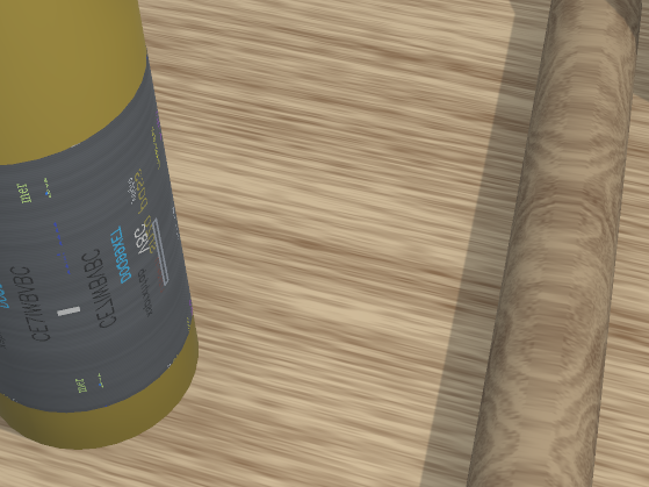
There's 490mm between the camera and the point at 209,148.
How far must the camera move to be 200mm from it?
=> 290mm
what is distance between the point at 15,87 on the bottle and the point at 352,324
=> 170mm
